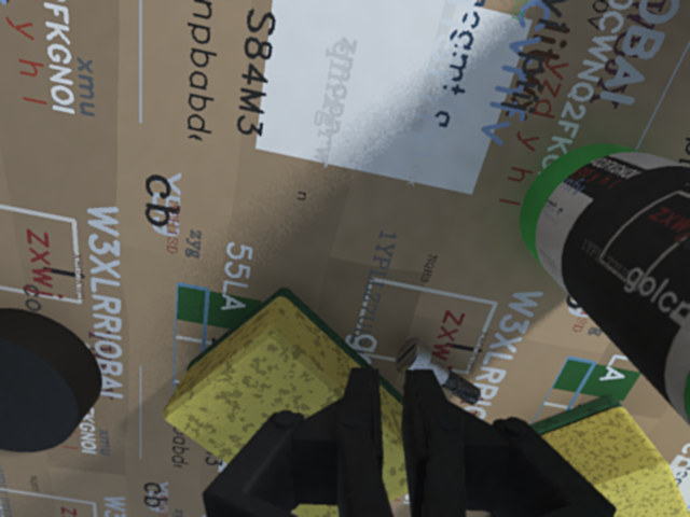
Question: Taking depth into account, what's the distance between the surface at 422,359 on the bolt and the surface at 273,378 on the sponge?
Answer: I'd say 0.055 m.

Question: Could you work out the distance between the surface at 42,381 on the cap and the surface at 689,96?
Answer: Straight line: 0.244 m.

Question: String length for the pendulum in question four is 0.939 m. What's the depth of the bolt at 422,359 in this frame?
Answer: 0.157 m from the camera.

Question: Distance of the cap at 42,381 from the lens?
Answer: I'd estimate 0.16 m.

